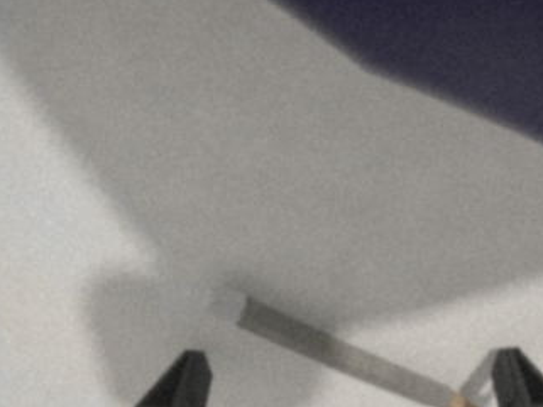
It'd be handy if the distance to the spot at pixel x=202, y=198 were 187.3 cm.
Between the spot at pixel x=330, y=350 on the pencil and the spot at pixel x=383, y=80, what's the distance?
6.2 cm.
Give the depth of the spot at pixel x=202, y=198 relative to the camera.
9.6 cm.
